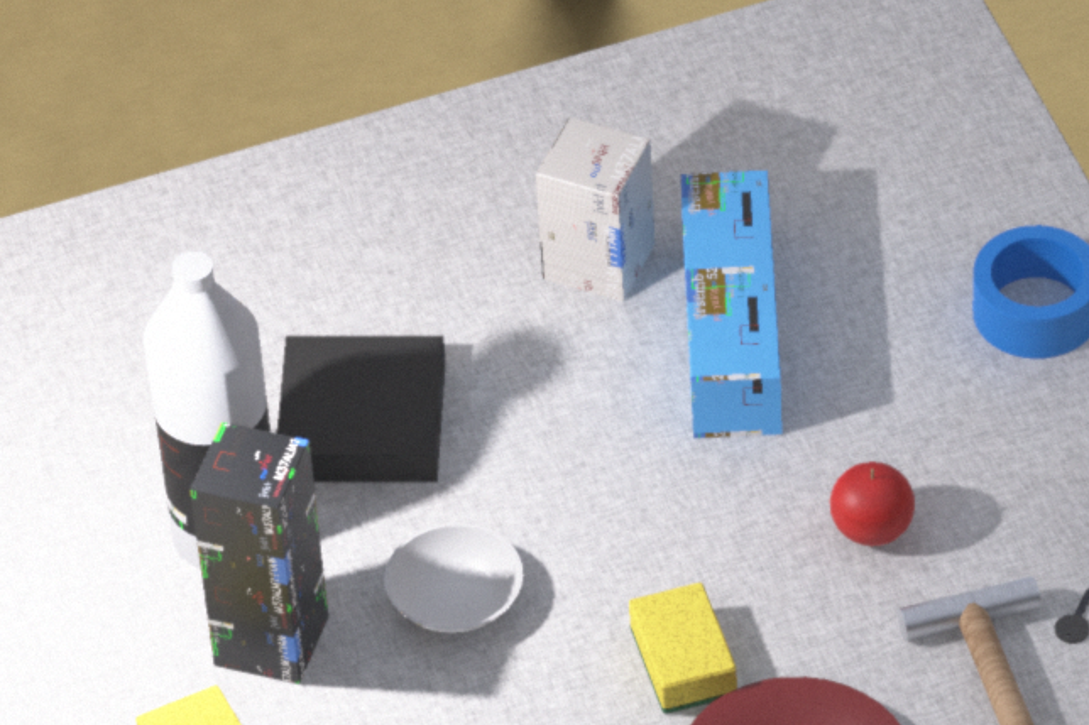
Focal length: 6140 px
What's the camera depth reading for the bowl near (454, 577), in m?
4.85
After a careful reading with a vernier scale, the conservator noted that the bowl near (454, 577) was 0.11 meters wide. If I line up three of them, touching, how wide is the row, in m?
0.33
